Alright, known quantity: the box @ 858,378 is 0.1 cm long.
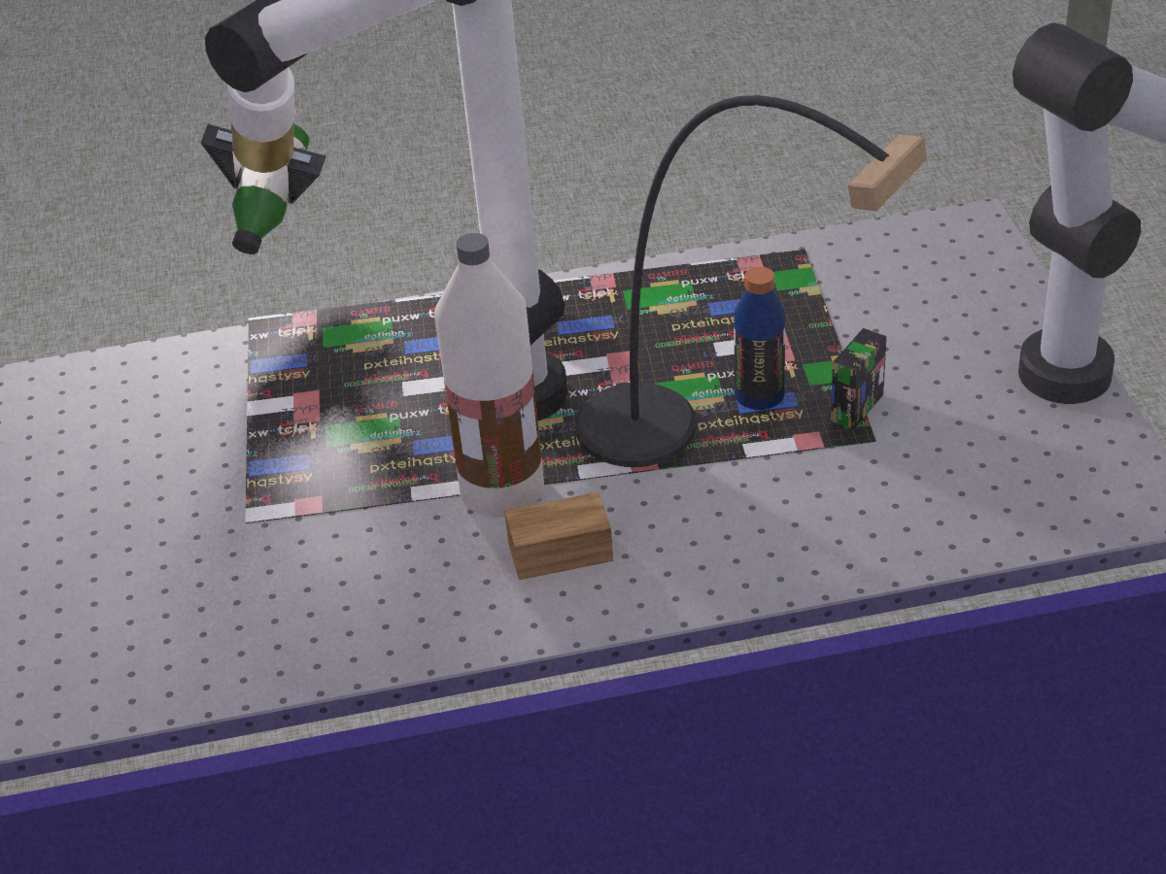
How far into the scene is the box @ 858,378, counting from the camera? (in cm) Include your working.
0.1 cm can't be right, so I'll go by the picture.
Physical size ≈ 10.1 cm
Edges: (855, 427), (860, 331)
Size in the image = sqrt((860 - 855)^2 + (427 - 331)^2) = 96 px
Focal length ≈ 1900 px
Distance from the camera = focal length * physical size / size in the image = 1900 * 10.1 / 96 = 199.9 cm
